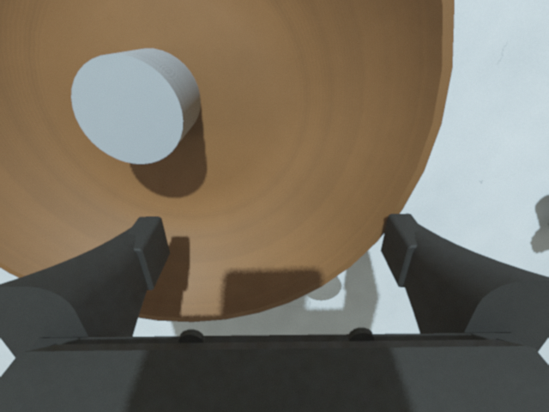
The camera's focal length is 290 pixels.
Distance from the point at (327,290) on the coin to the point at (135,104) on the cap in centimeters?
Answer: roughly 14 centimeters
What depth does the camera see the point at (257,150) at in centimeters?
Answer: roughly 13 centimeters
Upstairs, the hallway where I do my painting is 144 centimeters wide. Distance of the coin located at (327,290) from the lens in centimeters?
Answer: roughly 18 centimeters
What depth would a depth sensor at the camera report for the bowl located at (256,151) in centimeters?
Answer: roughly 13 centimeters
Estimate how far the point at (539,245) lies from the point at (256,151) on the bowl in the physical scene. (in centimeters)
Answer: roughly 17 centimeters
